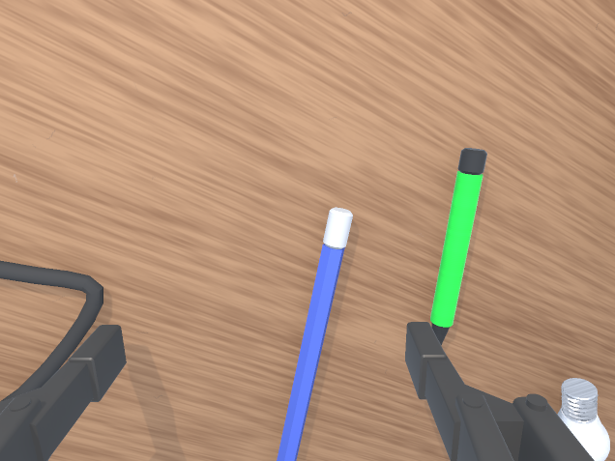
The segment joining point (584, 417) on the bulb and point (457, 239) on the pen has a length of 10.7 cm.
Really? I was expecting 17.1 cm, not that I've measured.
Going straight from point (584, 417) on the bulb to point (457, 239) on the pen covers 10.7 cm.
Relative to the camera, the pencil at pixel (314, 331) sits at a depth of 16.5 cm.
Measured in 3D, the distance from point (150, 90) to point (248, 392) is 11.8 cm.
